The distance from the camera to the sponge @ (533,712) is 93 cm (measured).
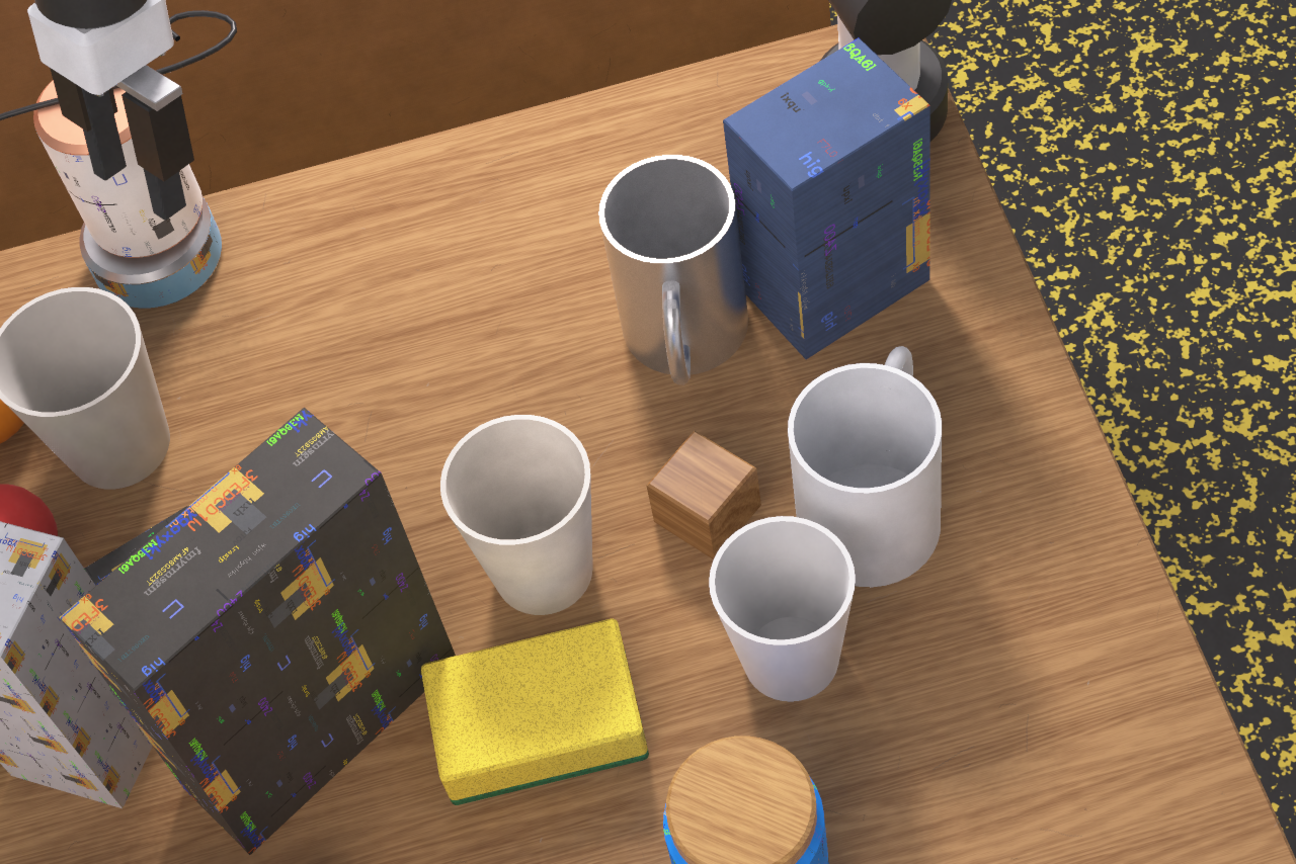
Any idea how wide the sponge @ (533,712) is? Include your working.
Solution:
Distance from the camera: about 93.0 cm (your figure)
Edge pixels: (515, 641), (548, 782)
Apparent size = sqrt((548 - 515)^2 + (782 - 641)^2) = 145 px
Focal length: about 2190 px
Real size = distance from the camera * apparent size / focal length = 93.0 * 145 / 2190 = 6.2 cm
